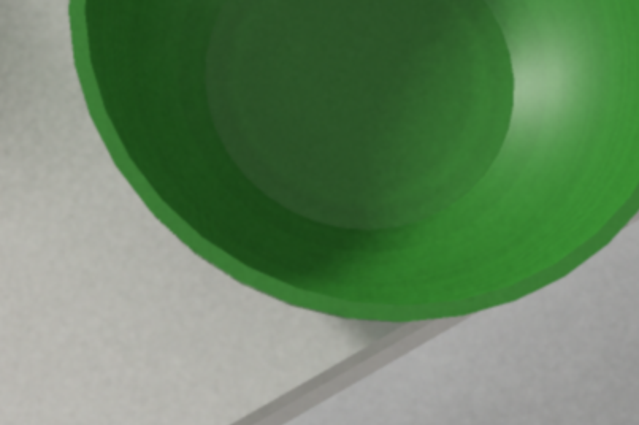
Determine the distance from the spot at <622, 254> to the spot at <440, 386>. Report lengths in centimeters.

In the real scene, the spot at <622, 254> and the spot at <440, 386> are separated by 12.1 cm, point to point.

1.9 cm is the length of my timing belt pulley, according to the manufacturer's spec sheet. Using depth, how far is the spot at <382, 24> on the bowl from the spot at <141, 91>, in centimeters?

A string stretched from the spot at <382, 24> on the bowl to the spot at <141, 91> would measure 5.5 cm.

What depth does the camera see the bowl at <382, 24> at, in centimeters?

Seen from the camera, the bowl at <382, 24> lies at a depth of 45.3 cm.

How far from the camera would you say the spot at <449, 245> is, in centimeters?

Along the camera's viewing axis, the spot at <449, 245> is 43.5 cm out.

